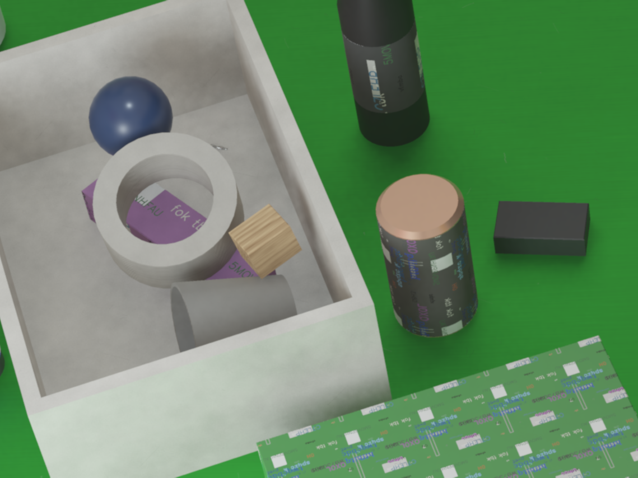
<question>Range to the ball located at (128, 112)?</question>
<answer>Roughly 6.4 feet.</answer>
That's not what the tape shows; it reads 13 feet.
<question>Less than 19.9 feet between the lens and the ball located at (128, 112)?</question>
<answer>yes</answer>
